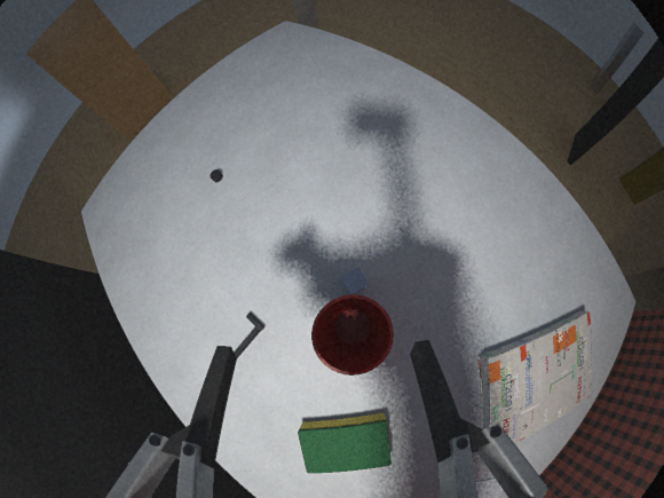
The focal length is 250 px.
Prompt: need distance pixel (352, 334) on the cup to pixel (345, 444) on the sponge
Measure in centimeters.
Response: 14 cm.

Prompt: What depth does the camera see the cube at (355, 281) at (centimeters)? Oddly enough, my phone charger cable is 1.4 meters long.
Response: 28.5 cm.

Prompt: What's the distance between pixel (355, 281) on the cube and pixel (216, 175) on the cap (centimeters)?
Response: 26.3 cm.

